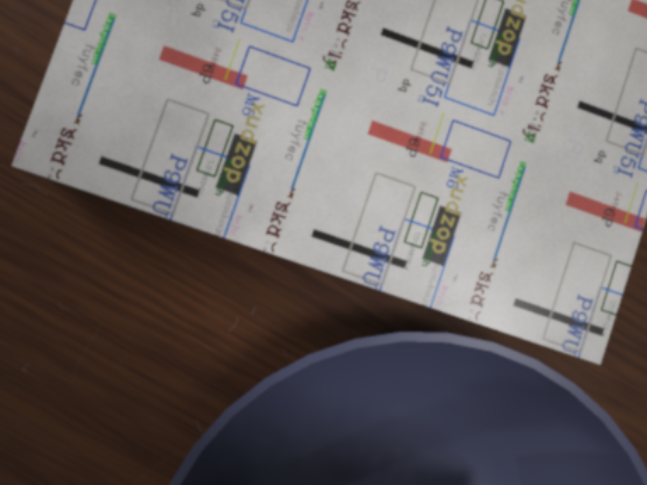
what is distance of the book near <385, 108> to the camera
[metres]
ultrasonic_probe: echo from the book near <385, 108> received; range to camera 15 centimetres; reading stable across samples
0.15 meters.
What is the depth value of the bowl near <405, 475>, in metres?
0.153 meters.
